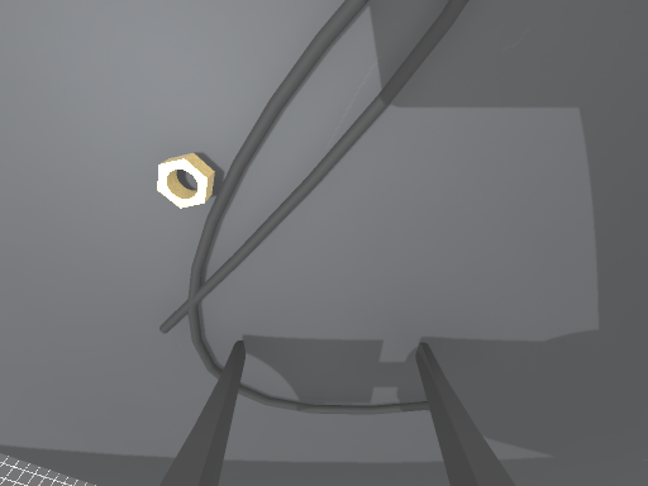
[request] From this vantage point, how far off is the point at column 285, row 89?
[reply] About 2.9 in
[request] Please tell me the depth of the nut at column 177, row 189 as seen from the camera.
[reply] About 3.4 in
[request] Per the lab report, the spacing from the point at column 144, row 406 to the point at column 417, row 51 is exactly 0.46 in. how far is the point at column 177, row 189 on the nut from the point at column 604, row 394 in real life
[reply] About 8.2 in
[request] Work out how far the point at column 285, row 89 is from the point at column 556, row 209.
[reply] About 3.5 in
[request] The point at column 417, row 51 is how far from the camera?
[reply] About 2.7 in
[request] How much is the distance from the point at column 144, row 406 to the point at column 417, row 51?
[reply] It looks closer to 7.2 in, so I'd double-check that 0.46 in.
